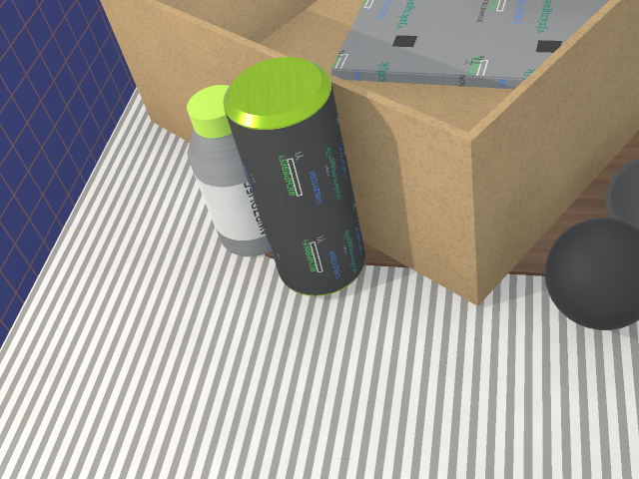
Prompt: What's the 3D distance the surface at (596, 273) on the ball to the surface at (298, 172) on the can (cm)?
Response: 15 centimeters

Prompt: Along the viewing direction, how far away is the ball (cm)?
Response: 37.4 centimeters

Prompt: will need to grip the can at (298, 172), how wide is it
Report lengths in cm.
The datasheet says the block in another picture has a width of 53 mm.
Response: 5.1 centimeters

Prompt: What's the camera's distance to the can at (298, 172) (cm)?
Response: 38.3 centimeters

